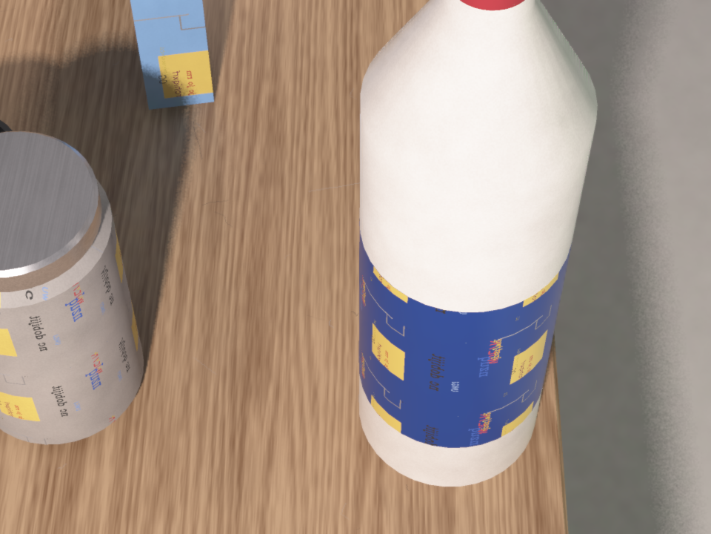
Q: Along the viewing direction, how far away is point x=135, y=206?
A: 83 cm.
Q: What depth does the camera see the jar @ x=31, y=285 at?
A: 63.7 cm.
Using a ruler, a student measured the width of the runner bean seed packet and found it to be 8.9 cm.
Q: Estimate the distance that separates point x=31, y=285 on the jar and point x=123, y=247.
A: 17.9 cm.
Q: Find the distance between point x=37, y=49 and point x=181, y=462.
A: 28.8 cm.
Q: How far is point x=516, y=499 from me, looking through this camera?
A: 73.2 cm.
